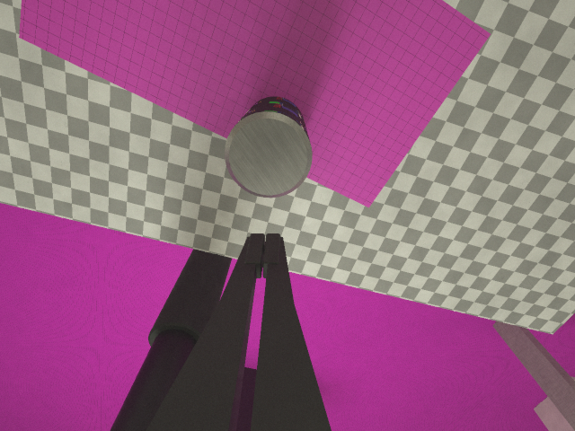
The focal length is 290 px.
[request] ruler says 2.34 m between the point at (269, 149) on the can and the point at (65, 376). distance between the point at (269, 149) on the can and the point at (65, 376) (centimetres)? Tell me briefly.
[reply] 234 cm, as you mentioned.
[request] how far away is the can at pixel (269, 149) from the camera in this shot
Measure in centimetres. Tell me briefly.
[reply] Depth: 21.2 cm.
